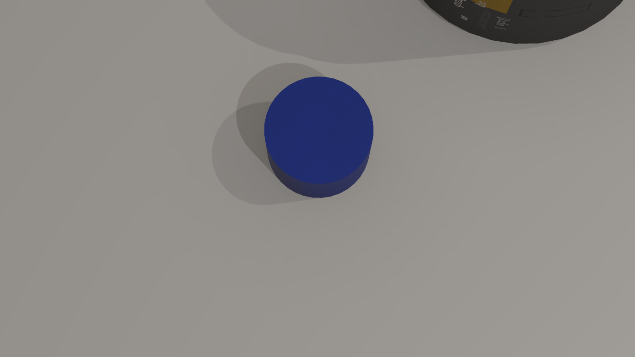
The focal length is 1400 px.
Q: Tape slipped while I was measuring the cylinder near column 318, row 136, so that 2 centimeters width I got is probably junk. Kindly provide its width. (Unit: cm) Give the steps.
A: Distance: about 42.0 cm
Opposite edges: (265, 145), (373, 128)
Apparent size = sqrt((373 - 265)^2 + (145 - 128)^2) = 109 px
Actual size = distance * apparent size / focal length = 42.0 * 109 / 1400 = 3.3 cm
